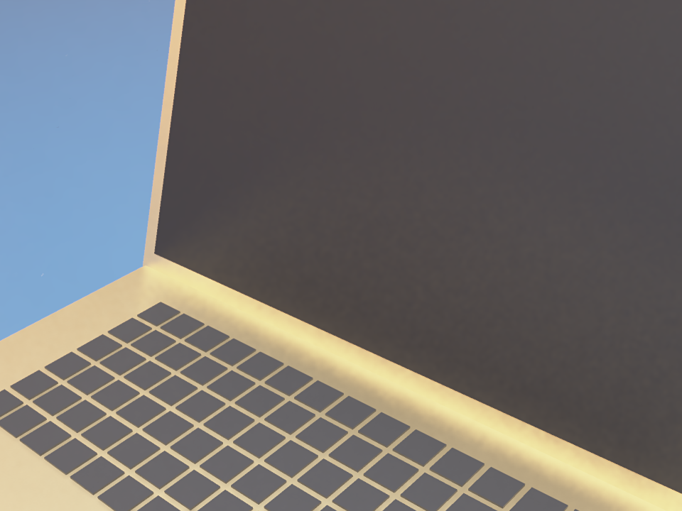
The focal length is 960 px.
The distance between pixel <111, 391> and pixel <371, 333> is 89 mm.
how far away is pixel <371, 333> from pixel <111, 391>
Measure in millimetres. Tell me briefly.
89 mm, going by the figure you gave.
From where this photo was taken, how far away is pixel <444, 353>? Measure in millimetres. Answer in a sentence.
That's 303 mm.
